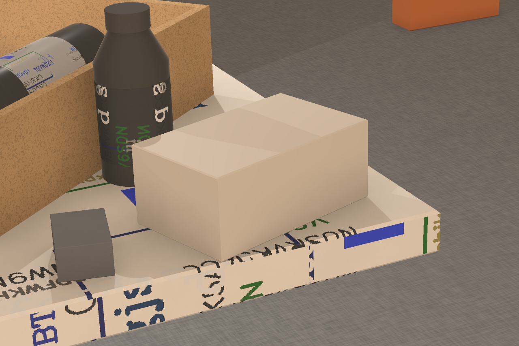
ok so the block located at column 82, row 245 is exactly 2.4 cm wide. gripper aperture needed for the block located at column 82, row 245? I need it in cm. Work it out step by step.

Physical size = 2.4 cm (your figure)
No estimate is needed, so the answer is 2.4 cm.
